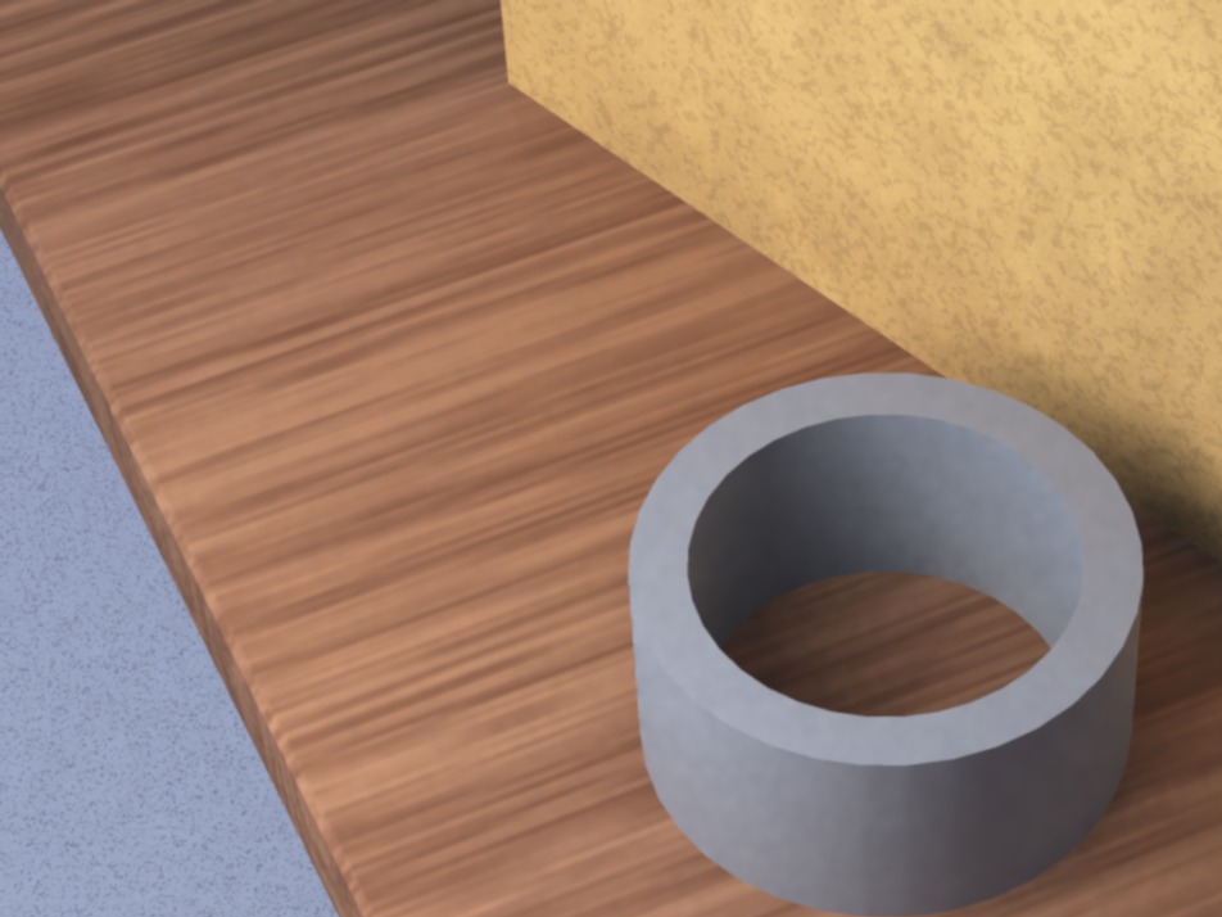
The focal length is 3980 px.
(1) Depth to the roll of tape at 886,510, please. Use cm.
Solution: Maybe 80.8 cm.
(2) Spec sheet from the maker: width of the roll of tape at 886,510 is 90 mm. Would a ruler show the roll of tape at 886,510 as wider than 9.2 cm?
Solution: nope
